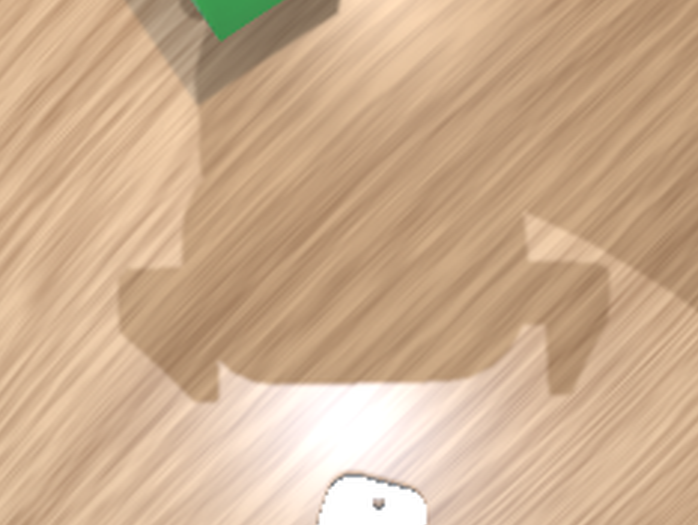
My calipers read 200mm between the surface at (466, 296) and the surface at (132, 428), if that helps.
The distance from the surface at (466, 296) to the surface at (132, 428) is 200mm.
